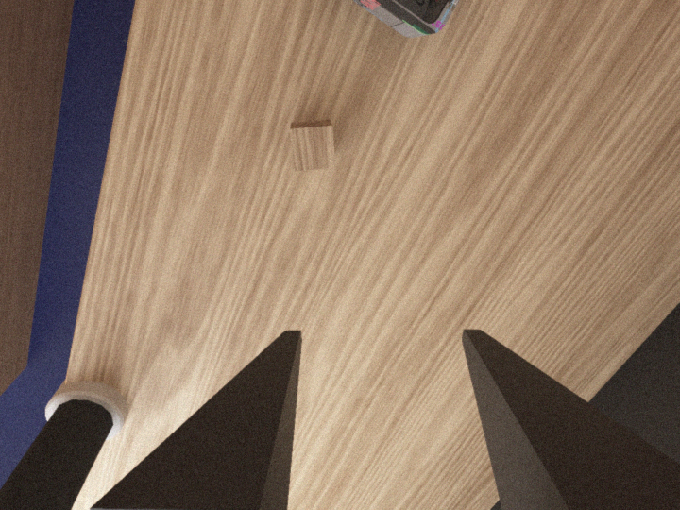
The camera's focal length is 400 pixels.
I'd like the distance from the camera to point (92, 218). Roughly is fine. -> about 104 cm
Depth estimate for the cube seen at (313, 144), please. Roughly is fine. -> about 35 cm
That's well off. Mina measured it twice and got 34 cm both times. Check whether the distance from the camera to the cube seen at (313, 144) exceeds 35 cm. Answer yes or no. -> no
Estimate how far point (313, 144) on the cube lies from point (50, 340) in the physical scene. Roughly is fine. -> about 122 cm
